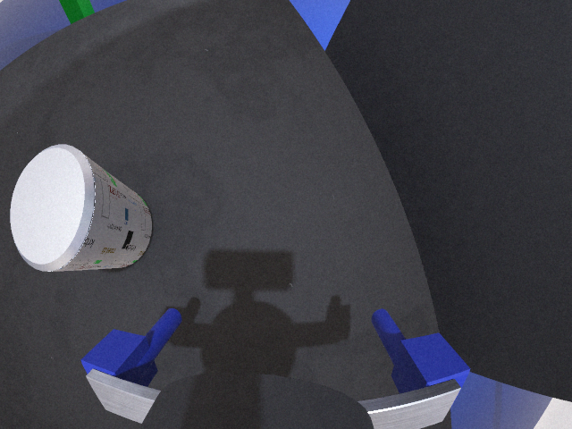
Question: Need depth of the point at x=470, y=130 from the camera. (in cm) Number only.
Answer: 32

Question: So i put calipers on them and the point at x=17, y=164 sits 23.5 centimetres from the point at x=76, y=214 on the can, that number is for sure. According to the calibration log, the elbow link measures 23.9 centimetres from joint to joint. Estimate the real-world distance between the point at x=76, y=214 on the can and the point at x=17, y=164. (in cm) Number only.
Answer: 23.5

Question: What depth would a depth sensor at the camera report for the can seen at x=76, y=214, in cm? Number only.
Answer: 8.8

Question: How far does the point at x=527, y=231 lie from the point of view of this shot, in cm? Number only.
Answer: 24.6

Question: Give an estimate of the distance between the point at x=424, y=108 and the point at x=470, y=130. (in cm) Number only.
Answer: 10.2

